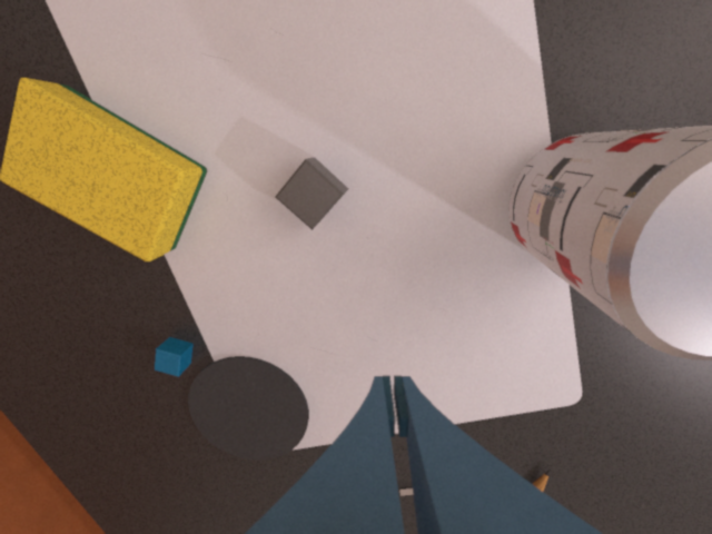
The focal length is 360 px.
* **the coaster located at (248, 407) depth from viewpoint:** 273 millimeters
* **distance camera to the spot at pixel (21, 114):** 192 millimeters
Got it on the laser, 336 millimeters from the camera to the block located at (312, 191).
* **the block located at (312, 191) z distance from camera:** 336 millimeters
